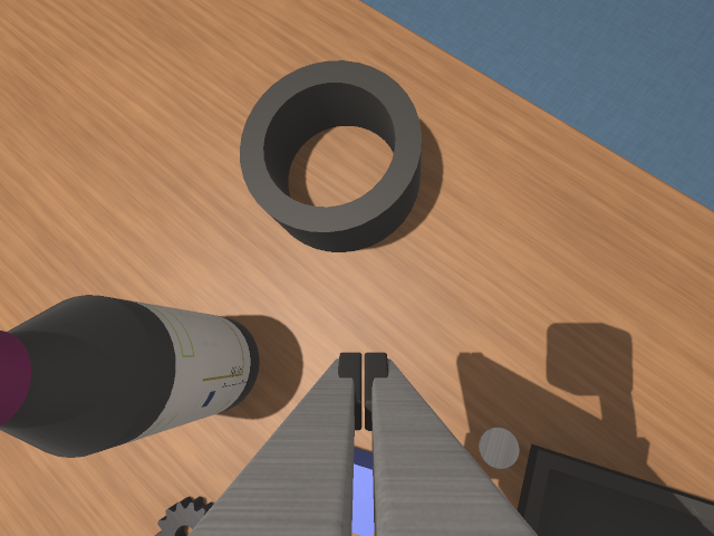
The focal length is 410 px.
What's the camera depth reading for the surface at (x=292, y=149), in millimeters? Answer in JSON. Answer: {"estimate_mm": 281}
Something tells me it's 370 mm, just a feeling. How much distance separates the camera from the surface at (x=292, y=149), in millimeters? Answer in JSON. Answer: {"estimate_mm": 281}
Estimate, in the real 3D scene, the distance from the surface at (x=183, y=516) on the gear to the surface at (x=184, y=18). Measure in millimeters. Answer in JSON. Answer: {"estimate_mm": 352}
